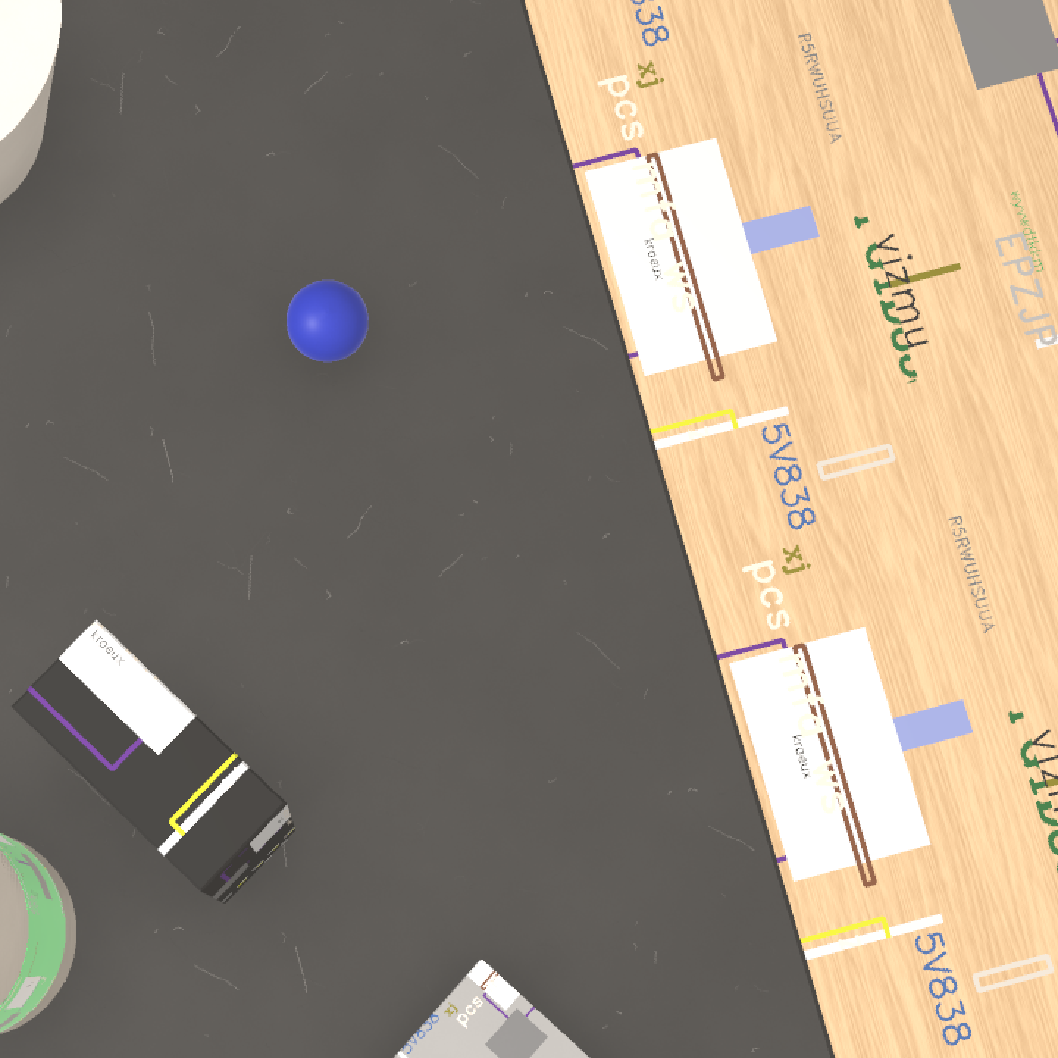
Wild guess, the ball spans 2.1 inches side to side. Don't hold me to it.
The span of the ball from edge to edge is 1.2 inches.
